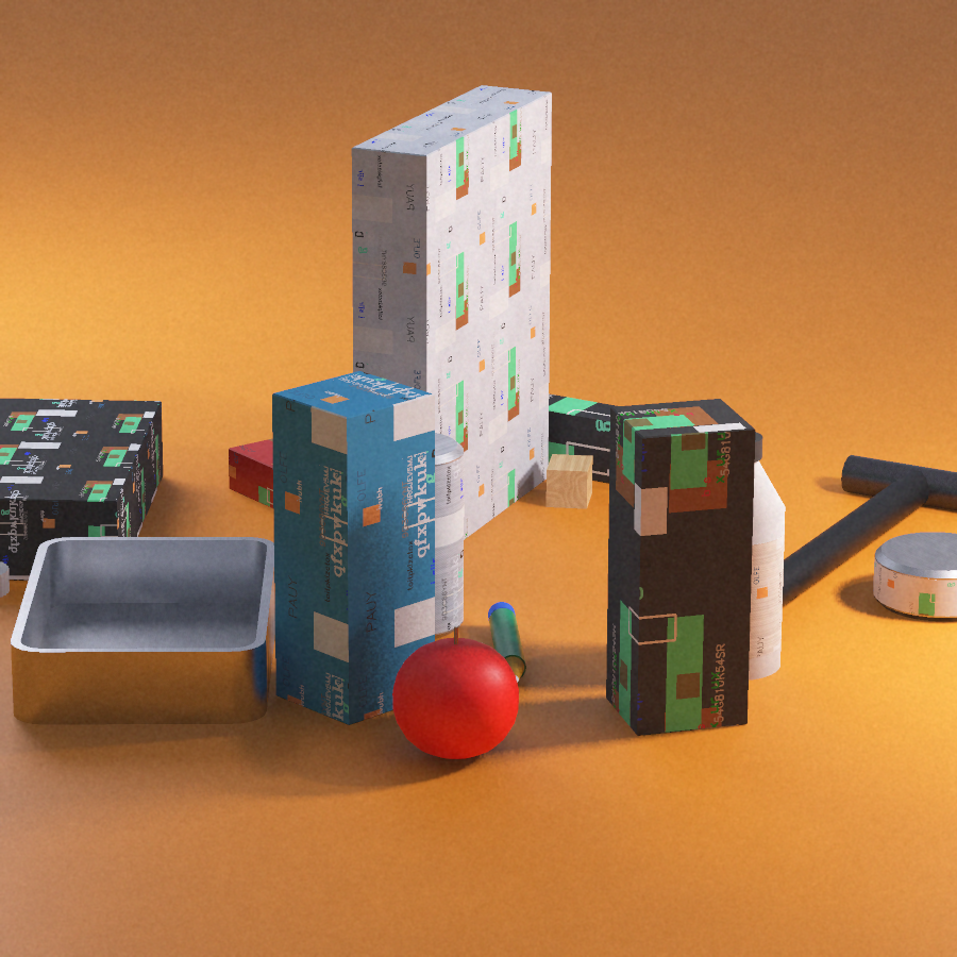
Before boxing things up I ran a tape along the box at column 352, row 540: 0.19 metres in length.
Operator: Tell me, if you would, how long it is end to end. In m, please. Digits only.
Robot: 0.19
